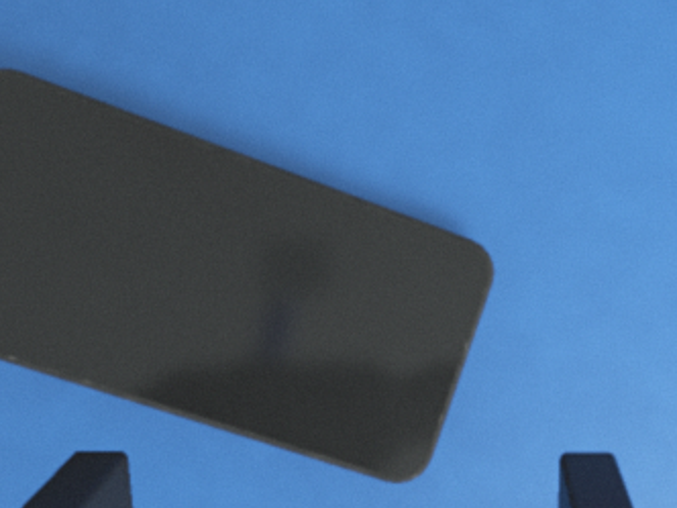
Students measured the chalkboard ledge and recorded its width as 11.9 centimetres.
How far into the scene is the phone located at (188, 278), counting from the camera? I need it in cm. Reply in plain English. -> Somewhere near 21.5 centimetres.
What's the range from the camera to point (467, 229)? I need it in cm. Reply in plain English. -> That's 22.6 centimetres.
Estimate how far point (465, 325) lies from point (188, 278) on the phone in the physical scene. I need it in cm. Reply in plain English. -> roughly 7.3 centimetres
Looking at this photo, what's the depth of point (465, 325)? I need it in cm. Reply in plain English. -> Its depth is about 21.7 centimetres.
